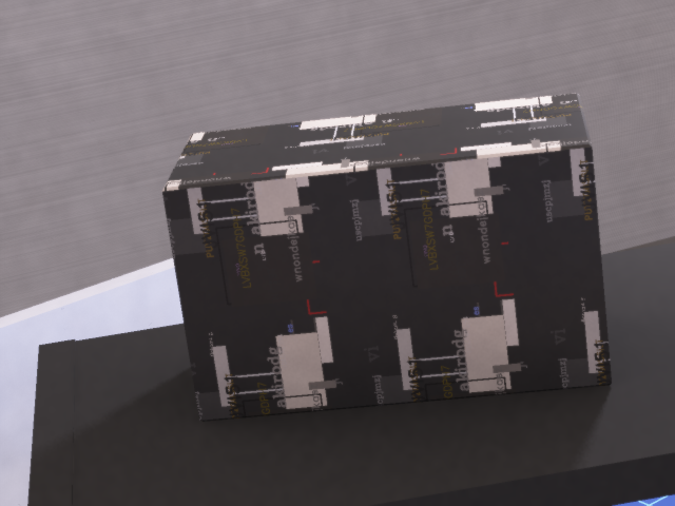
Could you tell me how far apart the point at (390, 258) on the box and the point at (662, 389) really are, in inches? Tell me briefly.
Straight line: 3.5 inches.
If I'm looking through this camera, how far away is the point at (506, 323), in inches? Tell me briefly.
21.2 inches from the camera.
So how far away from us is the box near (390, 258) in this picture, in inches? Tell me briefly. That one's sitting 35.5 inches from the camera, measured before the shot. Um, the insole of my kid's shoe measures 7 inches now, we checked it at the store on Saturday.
35.5 inches, going by the figure you gave.
